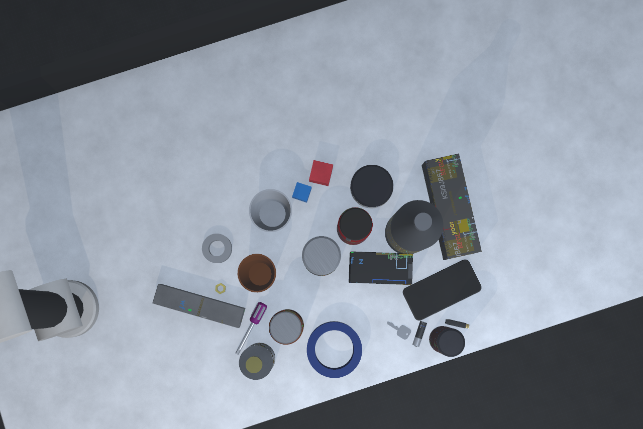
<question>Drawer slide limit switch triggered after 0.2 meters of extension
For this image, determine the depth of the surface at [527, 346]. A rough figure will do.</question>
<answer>2.8 meters</answer>
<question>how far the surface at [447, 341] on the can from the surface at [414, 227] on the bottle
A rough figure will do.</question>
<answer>0.3 meters</answer>
